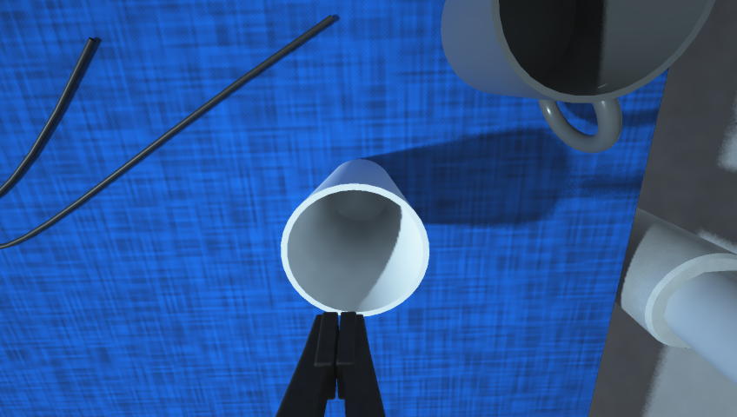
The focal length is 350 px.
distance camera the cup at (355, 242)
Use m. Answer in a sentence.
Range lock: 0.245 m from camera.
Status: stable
The depth is 0.245 m.
